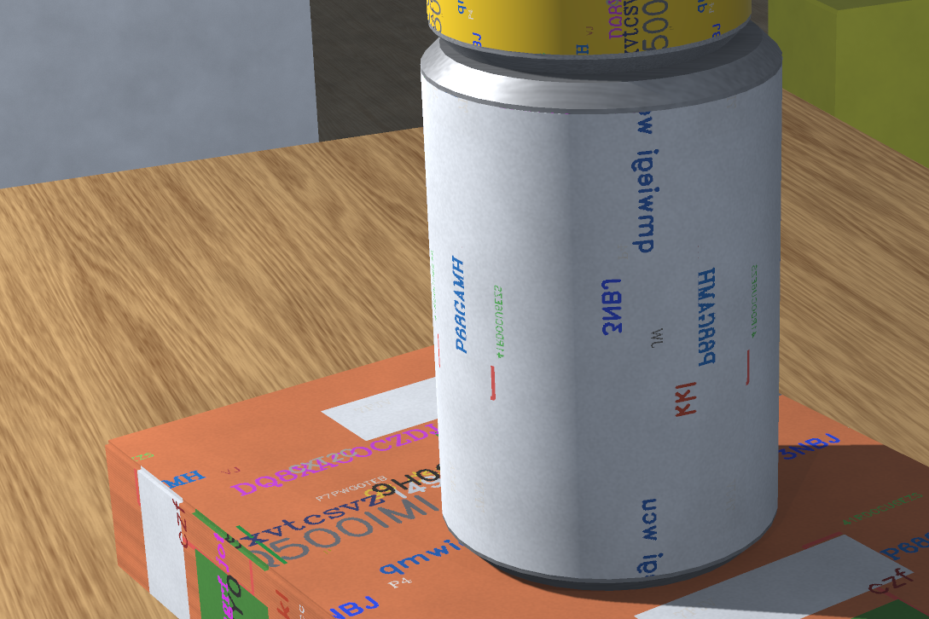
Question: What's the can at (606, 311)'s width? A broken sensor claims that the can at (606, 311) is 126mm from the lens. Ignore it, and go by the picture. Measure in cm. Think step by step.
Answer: Distance from the camera ≈ 47.7 cm
Endpoints: (432, 317), (779, 300)
Apparent size = sqrt((779 - 432)^2 + (317 - 300)^2) = 347 px
Focal length ≈ 2300 px
Actual size = distance from the camera * apparent size / focal length = 47.7 * 347 / 2300 = 7.2 cm
